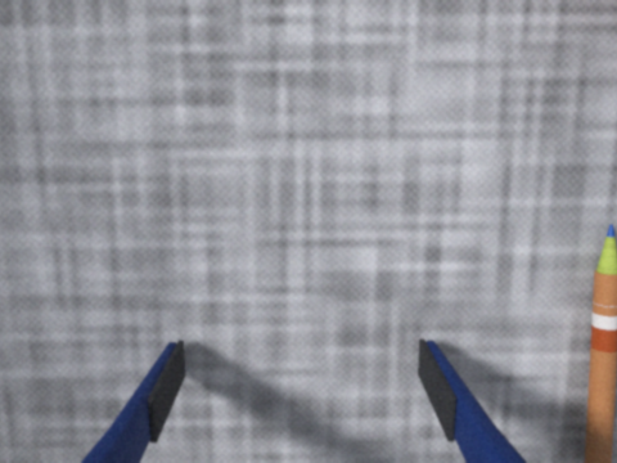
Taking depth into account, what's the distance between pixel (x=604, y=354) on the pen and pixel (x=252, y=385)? 10.8 centimetres.
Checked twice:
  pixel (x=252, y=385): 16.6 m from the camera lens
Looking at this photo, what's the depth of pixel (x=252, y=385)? About 16.6 centimetres, going by the photo. Is 16.6 m a typo?
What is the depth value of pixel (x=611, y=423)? 16.4 centimetres.
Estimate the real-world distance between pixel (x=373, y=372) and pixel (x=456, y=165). 7 centimetres.
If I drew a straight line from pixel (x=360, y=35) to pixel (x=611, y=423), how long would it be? 14.1 centimetres.
